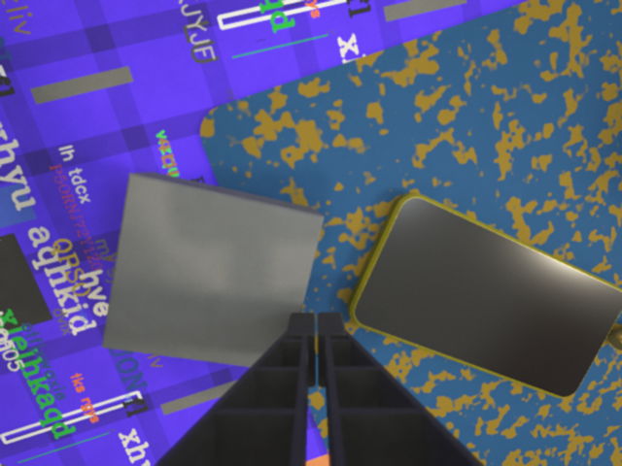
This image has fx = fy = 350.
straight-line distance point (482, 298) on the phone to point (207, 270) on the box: 0.135 m
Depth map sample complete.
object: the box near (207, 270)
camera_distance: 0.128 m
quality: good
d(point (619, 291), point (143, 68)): 0.252 m
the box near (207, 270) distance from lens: 0.128 m
